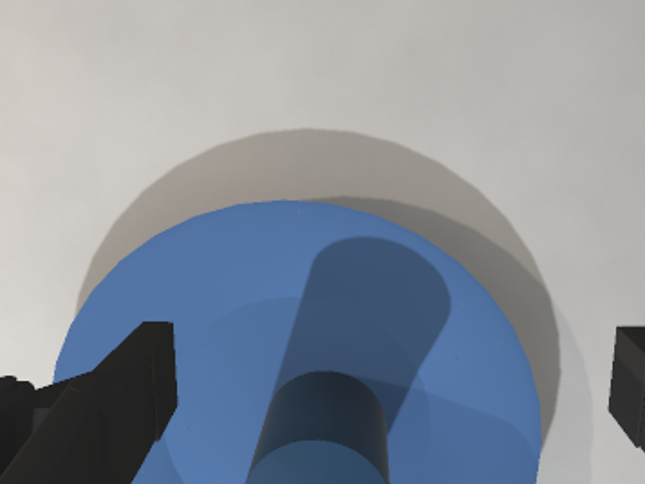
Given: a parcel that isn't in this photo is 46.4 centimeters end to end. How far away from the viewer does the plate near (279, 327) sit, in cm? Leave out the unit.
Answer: 26.7
